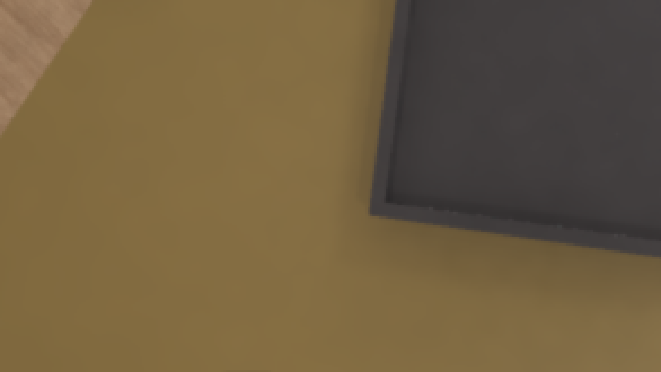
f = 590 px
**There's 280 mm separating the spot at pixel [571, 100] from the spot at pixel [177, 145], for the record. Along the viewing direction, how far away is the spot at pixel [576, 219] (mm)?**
about 349 mm

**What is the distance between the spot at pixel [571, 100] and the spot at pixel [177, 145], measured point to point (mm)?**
280 mm

